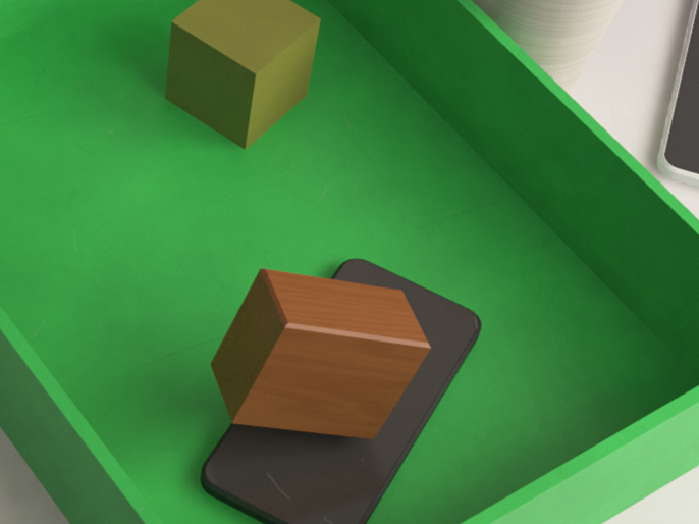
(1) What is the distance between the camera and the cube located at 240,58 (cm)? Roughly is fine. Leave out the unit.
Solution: 85
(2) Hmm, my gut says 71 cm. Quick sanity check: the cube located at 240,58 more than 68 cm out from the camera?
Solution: yep
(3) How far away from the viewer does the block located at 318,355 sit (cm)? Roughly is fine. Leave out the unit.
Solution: 73
